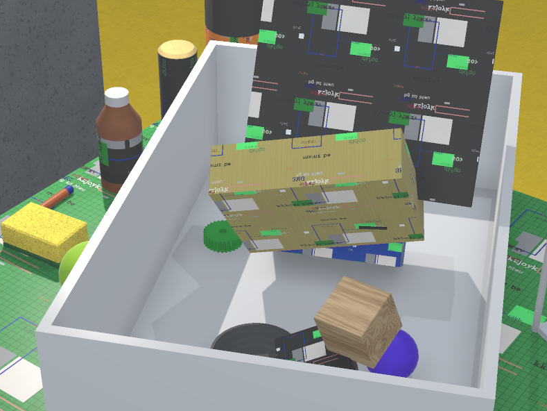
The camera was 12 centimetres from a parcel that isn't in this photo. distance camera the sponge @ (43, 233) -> About 137.9 centimetres from the camera.
